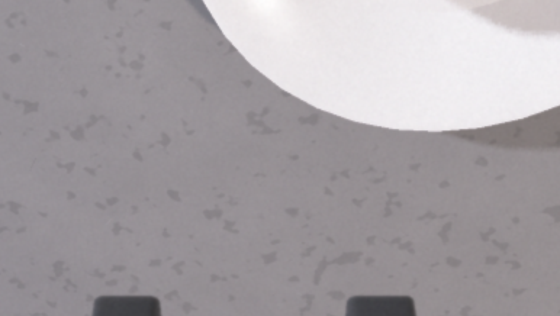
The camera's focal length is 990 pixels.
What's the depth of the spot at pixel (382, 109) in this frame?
~33 centimeters
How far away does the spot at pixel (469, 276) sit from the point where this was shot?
~41 centimeters
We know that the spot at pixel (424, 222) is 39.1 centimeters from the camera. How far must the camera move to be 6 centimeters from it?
33.1 centimeters
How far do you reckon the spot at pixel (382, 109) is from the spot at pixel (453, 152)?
~5 centimeters
